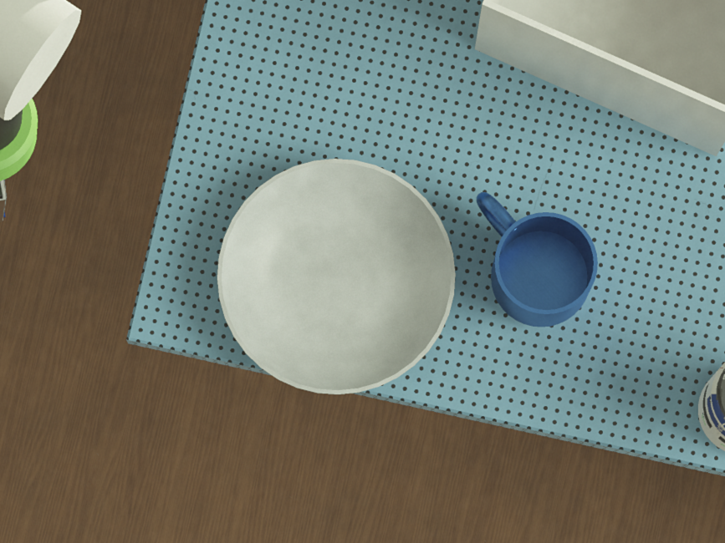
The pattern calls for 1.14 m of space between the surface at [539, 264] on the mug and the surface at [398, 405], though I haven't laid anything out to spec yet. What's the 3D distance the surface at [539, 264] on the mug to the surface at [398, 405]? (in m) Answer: ~0.82 m
